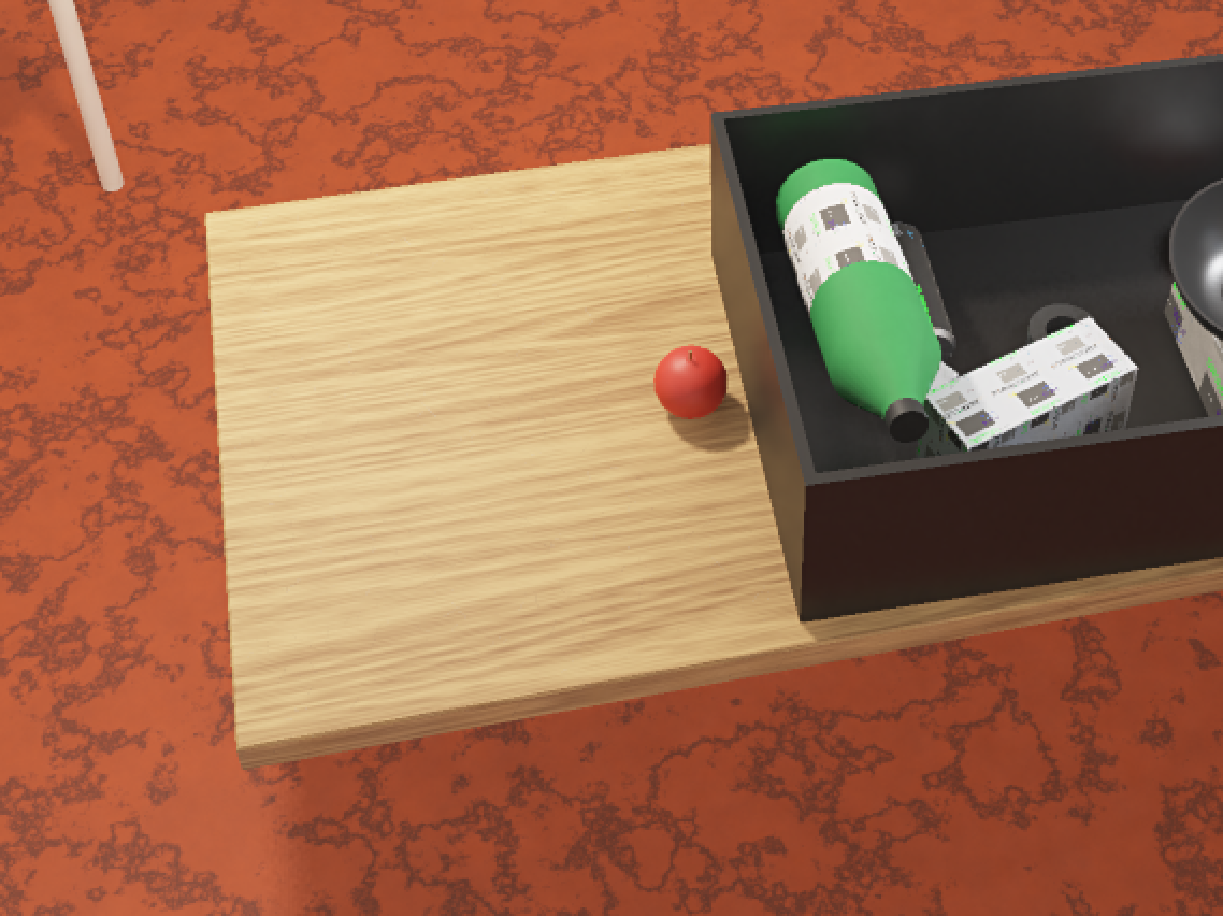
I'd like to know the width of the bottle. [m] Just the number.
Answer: 0.09
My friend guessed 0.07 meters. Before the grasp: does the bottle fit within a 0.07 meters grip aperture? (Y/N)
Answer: N
